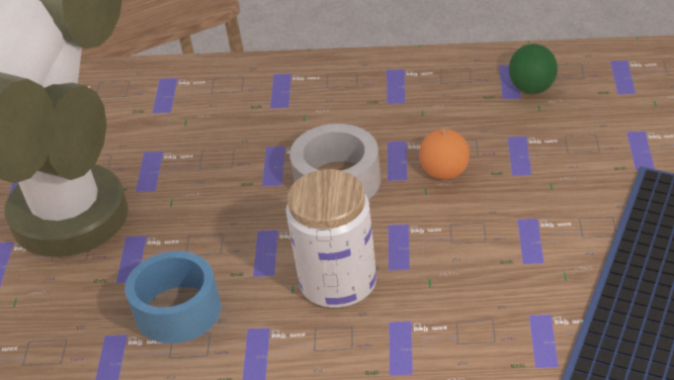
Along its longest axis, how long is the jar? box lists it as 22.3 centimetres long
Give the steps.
Actual size ≈ 22.3 cm (given)
Answer: 22.3 cm
